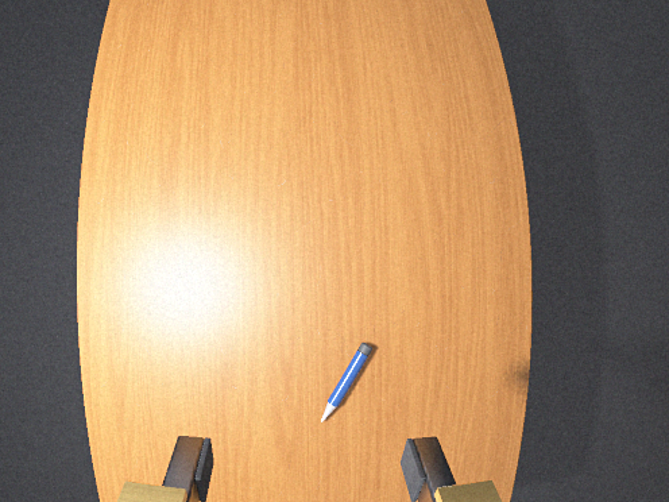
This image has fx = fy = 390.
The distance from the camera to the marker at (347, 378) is 386 mm.
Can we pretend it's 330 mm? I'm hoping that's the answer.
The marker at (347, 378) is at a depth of 386 mm.
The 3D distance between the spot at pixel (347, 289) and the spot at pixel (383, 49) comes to 291 mm.
